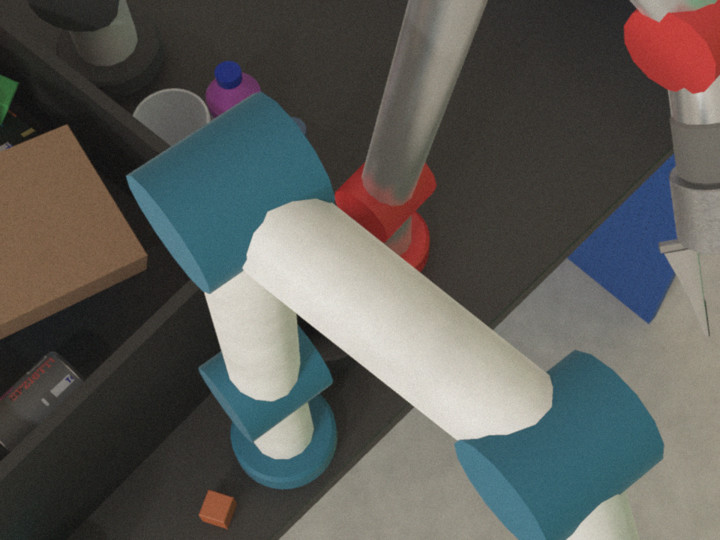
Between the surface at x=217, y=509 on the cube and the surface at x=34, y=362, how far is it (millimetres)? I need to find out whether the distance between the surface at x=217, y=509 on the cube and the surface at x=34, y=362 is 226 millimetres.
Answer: 285 mm or so.
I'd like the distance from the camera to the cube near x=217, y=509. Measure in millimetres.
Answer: Somewhere near 1166 mm.
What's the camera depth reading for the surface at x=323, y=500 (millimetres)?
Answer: Depth: 2067 mm.
